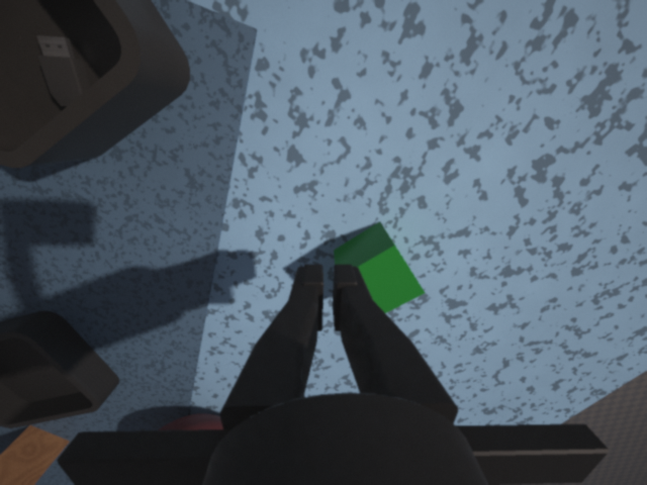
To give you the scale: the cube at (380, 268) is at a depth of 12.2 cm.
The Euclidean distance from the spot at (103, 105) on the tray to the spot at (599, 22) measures 20.9 cm.
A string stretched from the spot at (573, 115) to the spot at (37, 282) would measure 33 cm.
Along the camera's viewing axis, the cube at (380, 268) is 12.2 cm out.
